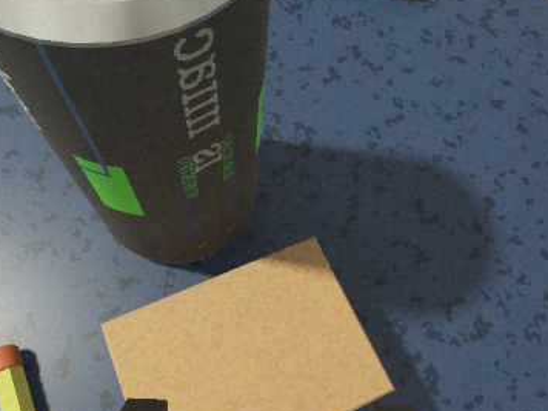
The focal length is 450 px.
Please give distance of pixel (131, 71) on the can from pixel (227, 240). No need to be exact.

0.1 metres

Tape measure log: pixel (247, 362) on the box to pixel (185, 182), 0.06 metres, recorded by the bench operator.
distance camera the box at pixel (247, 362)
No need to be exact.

0.14 metres

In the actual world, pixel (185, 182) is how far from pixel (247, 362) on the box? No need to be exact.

0.06 metres

